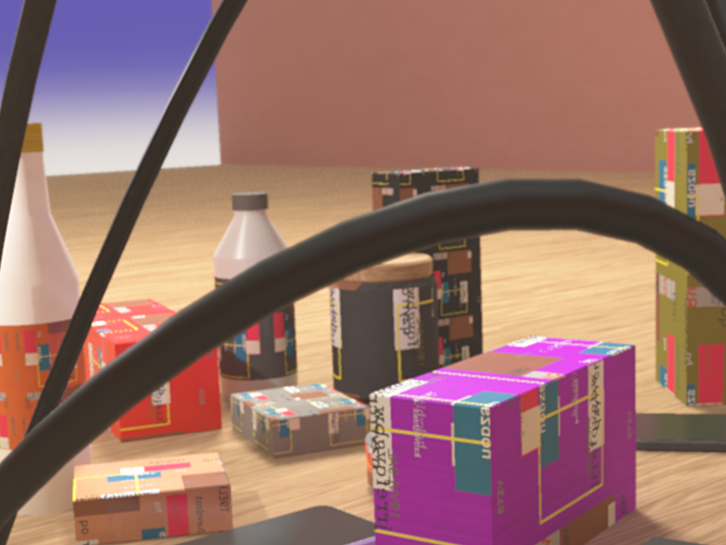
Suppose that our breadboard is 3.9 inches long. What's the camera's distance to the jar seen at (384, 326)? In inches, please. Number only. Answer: 38.5
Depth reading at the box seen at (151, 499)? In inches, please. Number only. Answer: 27.2
